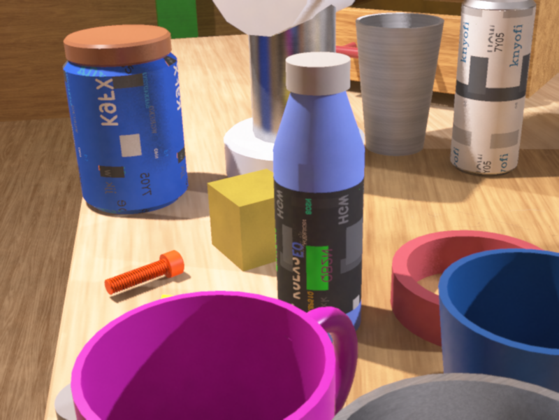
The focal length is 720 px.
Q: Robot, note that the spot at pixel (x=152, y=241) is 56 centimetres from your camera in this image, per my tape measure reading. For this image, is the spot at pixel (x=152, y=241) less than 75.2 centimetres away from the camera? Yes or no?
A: yes
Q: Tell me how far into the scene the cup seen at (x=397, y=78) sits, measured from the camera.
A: 66.5 centimetres
